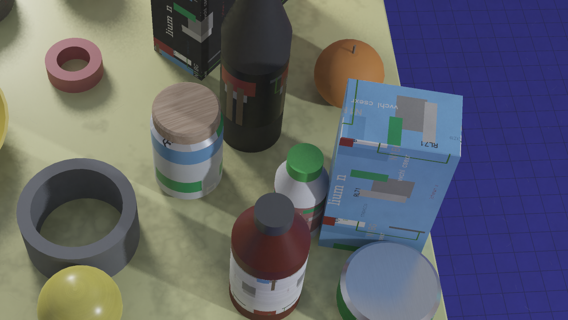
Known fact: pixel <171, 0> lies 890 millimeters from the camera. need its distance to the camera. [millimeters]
890 millimeters

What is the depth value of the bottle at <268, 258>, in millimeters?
724 millimeters

